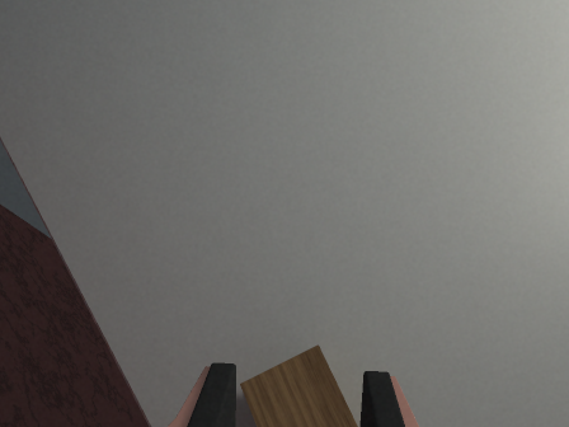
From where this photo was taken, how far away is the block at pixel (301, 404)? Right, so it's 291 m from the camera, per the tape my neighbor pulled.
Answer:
It looks closer to 291 millimetres, so I'd double-check that 291 m.
